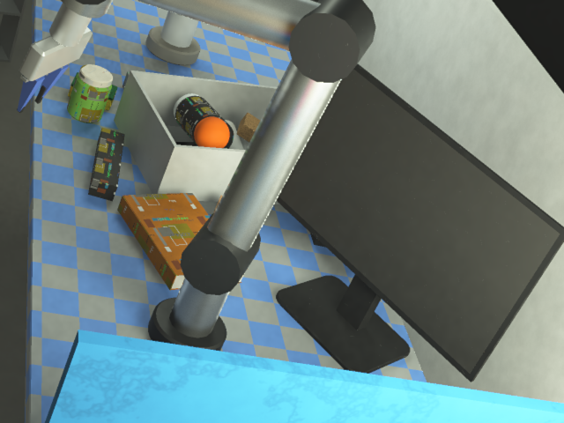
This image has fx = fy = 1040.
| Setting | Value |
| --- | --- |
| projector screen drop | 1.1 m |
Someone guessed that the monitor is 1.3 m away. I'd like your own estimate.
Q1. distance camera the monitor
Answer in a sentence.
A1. I'd say 1.7 m.

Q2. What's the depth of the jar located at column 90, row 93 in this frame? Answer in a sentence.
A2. Its depth is about 2 m.

